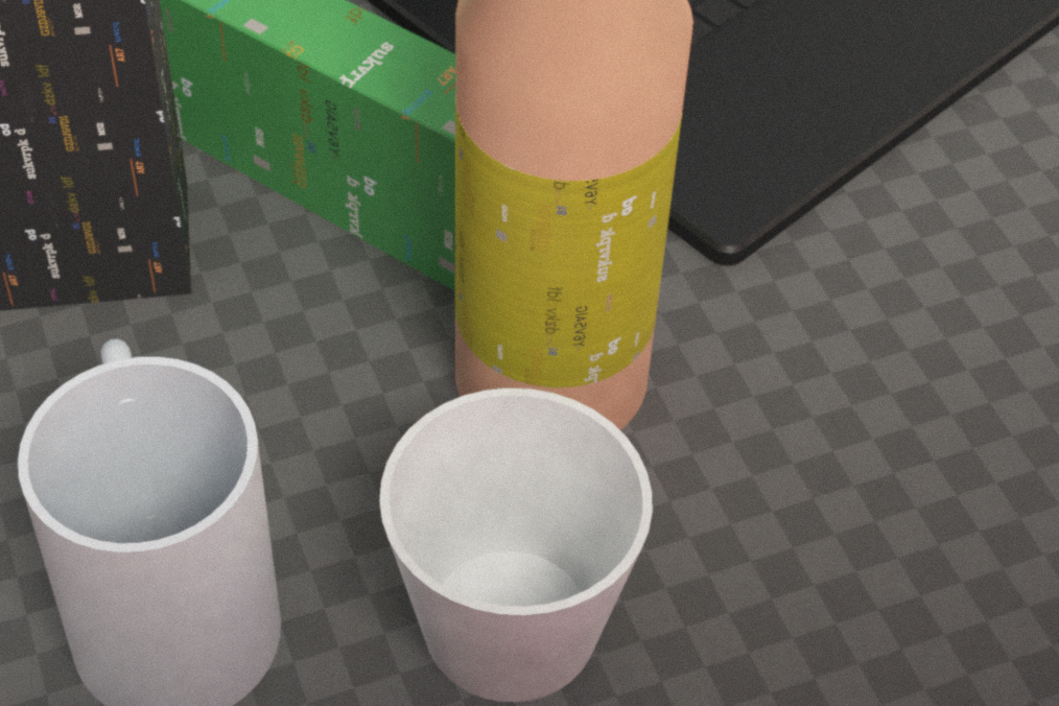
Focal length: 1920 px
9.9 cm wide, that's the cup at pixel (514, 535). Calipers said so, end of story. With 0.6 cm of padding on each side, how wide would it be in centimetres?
11.1
